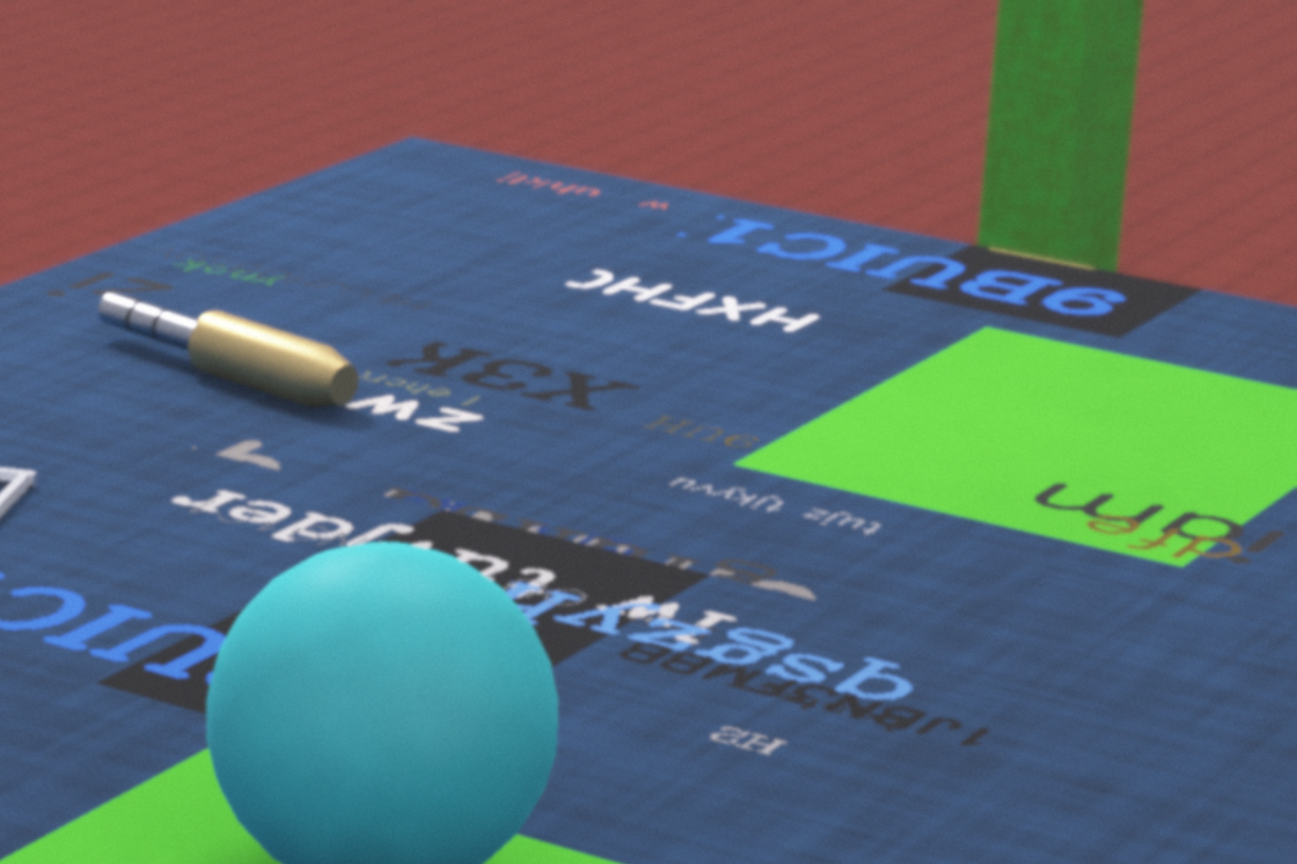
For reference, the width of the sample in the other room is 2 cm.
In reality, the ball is 4.9 cm wide.
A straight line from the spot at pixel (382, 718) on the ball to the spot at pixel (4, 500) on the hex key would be 18.8 cm long.
